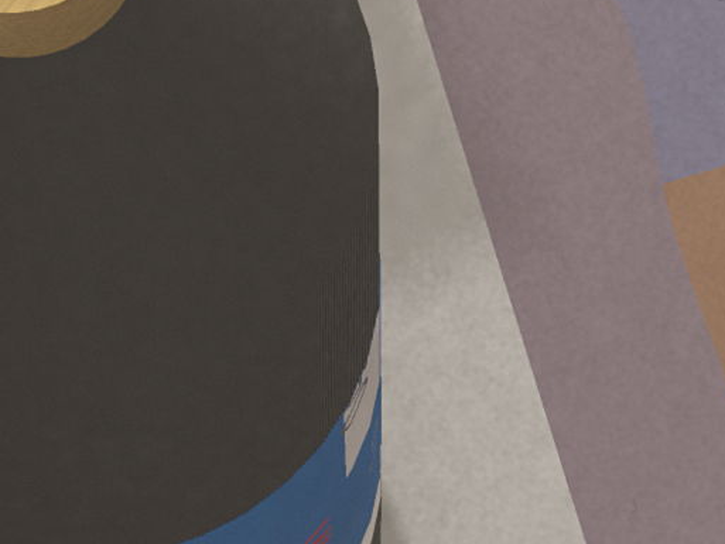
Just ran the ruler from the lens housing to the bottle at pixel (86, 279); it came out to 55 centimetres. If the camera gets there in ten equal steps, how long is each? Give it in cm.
5.5
